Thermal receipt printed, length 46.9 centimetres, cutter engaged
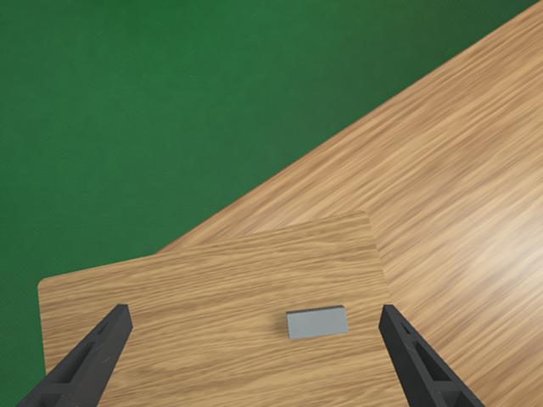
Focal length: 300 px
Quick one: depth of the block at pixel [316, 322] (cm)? 33.8 centimetres
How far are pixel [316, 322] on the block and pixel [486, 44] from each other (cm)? 42.4 centimetres
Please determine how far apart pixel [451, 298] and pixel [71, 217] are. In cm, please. 130.1 centimetres
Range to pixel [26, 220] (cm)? 119.3 centimetres
